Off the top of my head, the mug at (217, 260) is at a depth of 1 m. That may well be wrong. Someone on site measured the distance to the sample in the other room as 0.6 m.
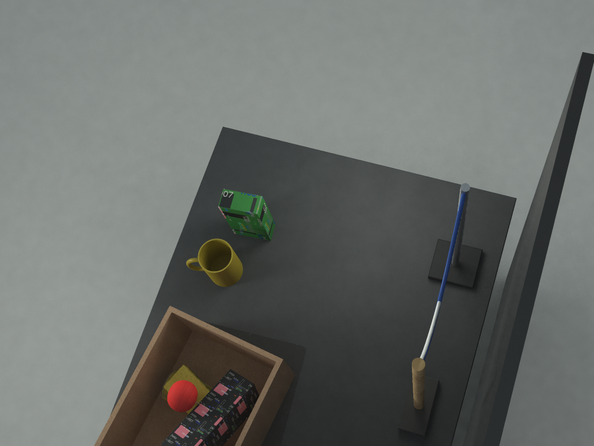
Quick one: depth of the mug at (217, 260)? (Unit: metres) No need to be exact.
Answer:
1.9 m from the camera.
